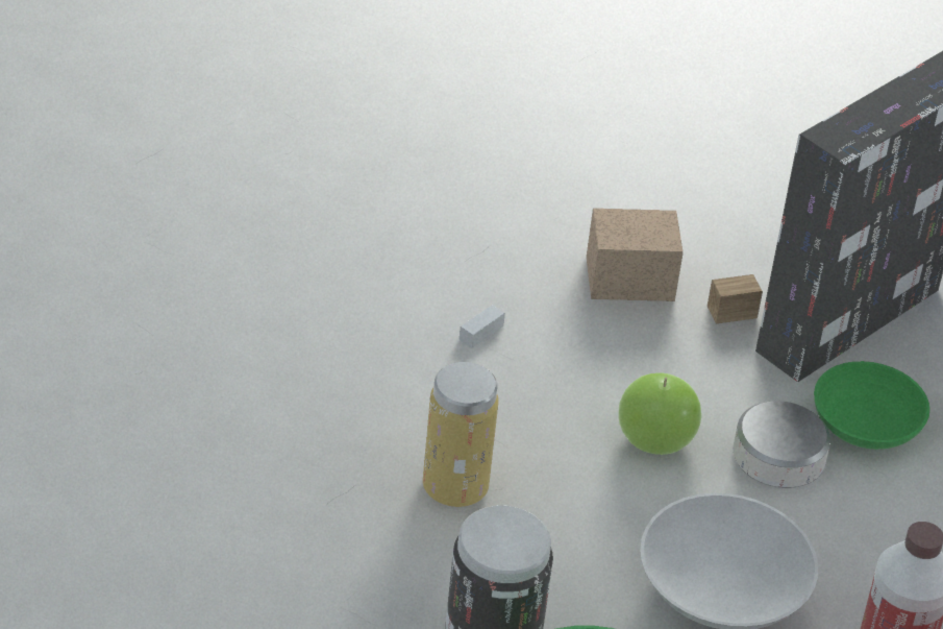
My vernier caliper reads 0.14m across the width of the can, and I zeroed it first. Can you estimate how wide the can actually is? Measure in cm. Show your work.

True size ≈ 14.0 cm (your figure)
No estimate is needed, so the answer is 14.0 cm.
